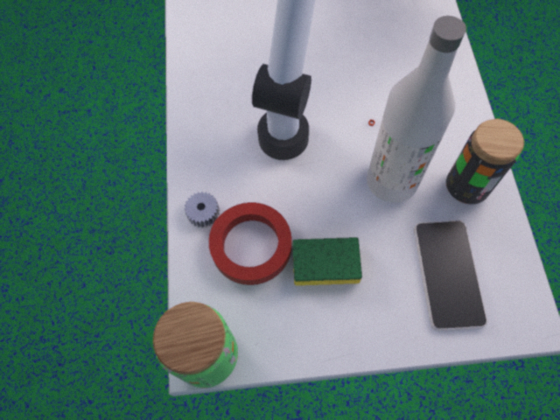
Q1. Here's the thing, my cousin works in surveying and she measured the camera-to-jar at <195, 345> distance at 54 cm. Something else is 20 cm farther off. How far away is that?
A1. 74 cm

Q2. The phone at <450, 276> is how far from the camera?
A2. About 68.2 cm

